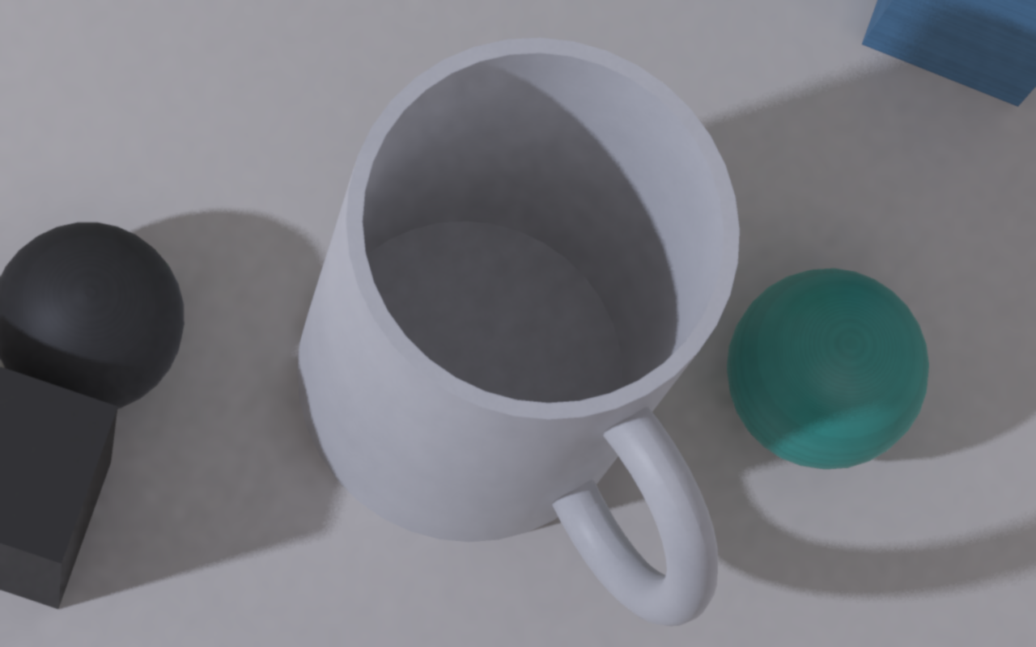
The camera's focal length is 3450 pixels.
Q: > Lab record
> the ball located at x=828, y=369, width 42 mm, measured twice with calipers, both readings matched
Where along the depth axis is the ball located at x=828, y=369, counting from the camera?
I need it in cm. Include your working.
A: True size = 4.2 cm (your figure)
Edges: (727, 369), (928, 369)
Size in the image = 928 - 727 = 201 px
Depth = focal length * true size / size in the image = 3450 * 4.2 / 201 = 72.1 cm
